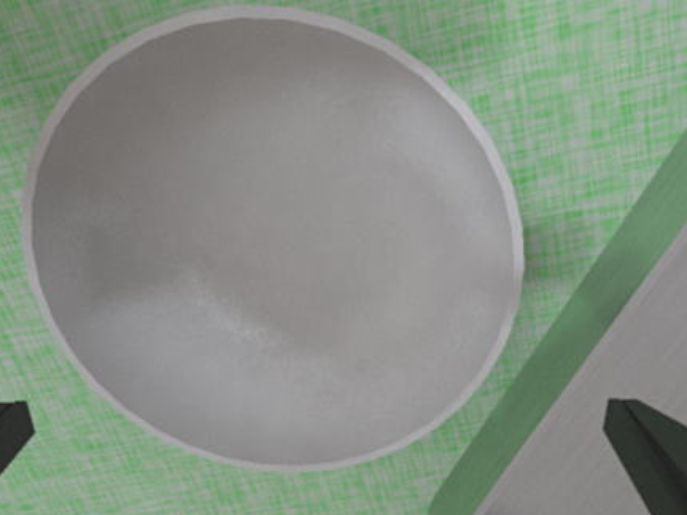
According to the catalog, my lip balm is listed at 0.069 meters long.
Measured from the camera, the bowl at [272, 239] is 0.212 meters away.
